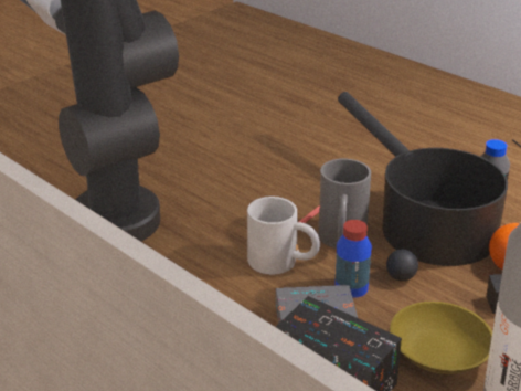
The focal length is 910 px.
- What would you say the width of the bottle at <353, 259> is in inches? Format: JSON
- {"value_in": 1.7}
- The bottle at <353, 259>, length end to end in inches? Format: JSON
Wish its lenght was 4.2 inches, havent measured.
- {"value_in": 4}
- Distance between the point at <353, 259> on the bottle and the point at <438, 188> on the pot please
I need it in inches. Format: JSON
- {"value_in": 11.1}
